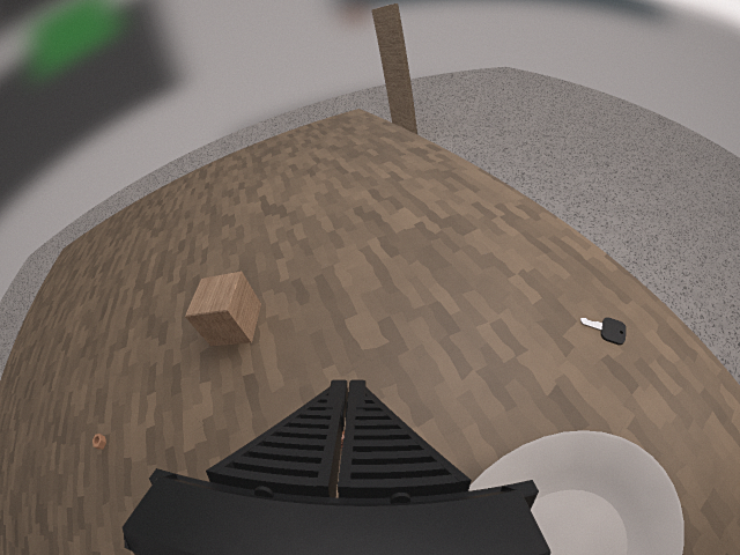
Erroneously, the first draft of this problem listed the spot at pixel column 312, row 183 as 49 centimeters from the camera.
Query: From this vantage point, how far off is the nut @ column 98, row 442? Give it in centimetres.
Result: about 22.4 centimeters
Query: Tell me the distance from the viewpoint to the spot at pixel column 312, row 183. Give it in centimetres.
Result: about 53.8 centimeters
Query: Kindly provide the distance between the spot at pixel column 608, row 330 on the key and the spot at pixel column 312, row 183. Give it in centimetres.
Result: about 49.1 centimeters
